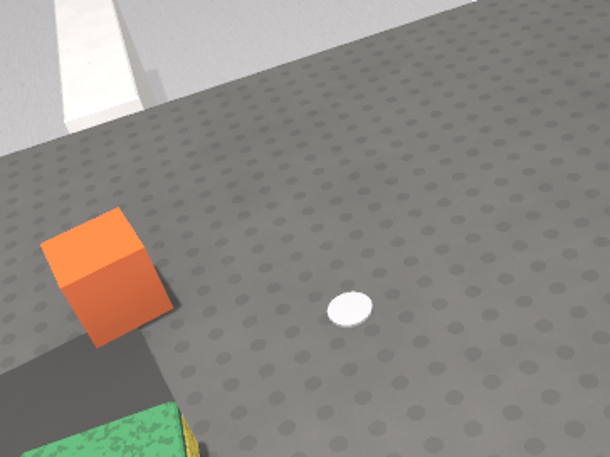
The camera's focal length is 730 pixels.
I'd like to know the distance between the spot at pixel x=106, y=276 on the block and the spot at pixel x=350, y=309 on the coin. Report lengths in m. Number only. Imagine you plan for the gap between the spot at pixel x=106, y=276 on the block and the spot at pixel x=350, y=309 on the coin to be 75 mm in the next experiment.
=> 0.105
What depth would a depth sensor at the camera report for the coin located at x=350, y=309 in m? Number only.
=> 0.314
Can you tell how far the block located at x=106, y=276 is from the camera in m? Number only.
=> 0.314
